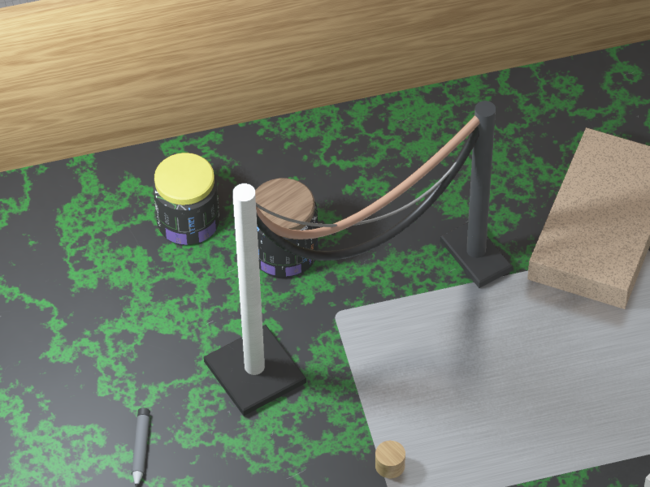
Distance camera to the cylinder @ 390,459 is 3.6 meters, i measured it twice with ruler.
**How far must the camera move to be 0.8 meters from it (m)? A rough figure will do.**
2.8 meters

